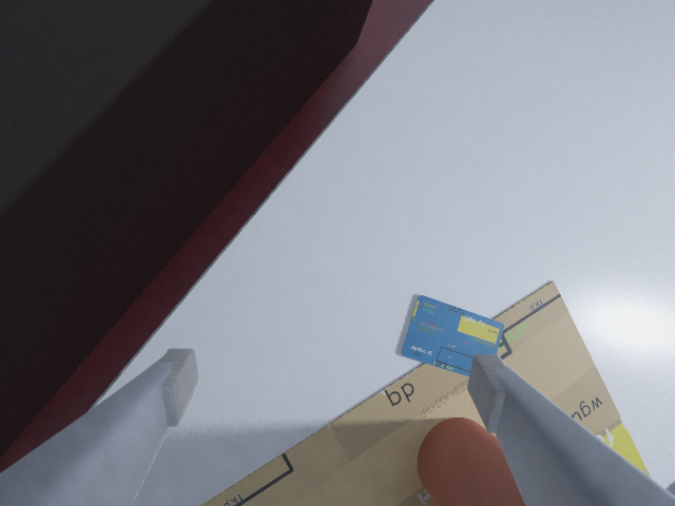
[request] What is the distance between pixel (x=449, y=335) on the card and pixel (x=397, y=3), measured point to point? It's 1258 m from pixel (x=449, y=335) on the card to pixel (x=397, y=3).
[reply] It looks closer to 1258 millimeters, so I'd double-check that 1258 m.
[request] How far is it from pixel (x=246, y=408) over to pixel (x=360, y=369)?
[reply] Estimated: 95 millimeters.
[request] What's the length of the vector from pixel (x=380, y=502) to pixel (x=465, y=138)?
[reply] The distance is about 320 millimeters.
